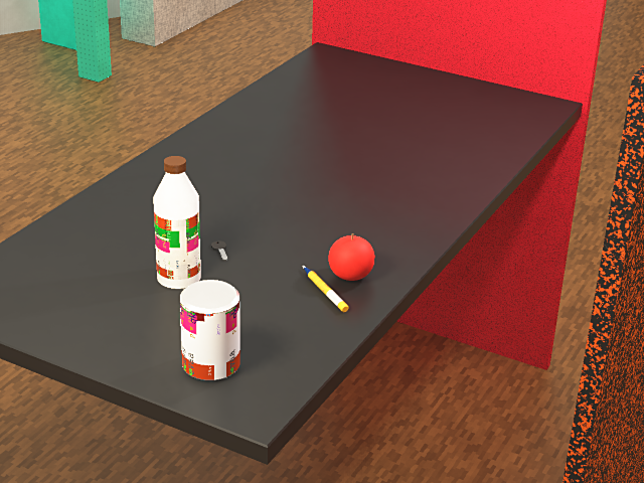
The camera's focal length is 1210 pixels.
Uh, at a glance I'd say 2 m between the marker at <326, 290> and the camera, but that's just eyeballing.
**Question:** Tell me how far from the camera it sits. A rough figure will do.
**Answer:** about 1.7 m

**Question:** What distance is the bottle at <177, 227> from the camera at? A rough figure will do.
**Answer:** about 1.7 m

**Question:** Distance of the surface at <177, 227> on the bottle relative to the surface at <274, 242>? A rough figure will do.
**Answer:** about 0.2 m

